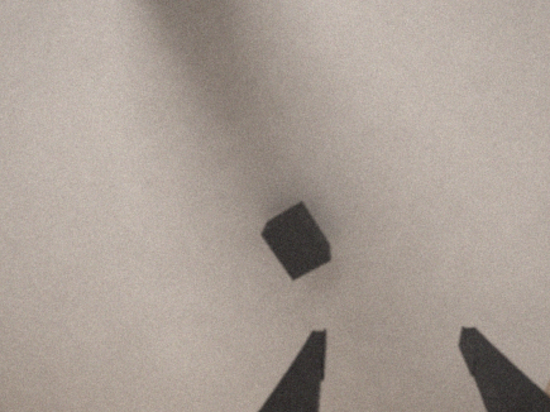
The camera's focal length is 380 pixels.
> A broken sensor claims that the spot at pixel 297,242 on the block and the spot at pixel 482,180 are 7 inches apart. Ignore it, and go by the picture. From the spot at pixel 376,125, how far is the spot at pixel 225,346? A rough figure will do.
8 inches
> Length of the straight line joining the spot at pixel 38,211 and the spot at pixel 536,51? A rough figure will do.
17 inches
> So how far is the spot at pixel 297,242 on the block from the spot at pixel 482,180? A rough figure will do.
5 inches
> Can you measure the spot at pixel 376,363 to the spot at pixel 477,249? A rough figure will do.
5 inches
